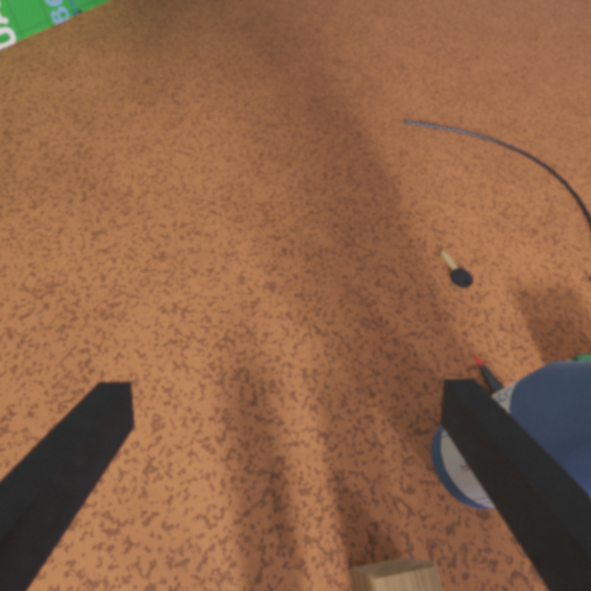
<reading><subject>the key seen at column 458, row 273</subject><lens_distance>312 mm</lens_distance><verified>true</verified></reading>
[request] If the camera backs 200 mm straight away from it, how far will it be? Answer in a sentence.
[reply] Going by the figure you gave, it's 512 mm.
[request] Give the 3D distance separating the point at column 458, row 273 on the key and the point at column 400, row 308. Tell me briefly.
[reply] Straight line: 67 mm.
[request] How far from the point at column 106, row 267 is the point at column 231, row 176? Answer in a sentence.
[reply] It comes to 141 mm.
